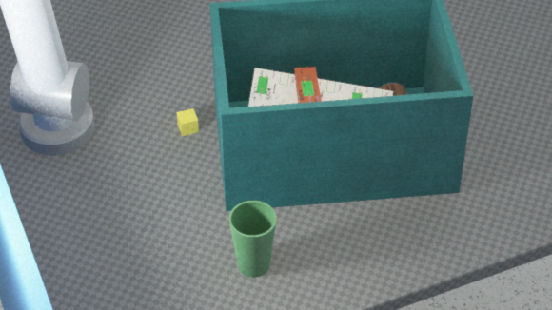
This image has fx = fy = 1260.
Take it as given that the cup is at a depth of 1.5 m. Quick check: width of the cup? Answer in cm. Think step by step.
Distance from the camera ~ 150.0 cm, as given
Opposite edges: (232, 239), (273, 239)
Apparent size = 273 - 232 = 41 px
True size = distance from the camera * apparent size / focal length = 150.0 * 41 / 1260 = 4.9 cm
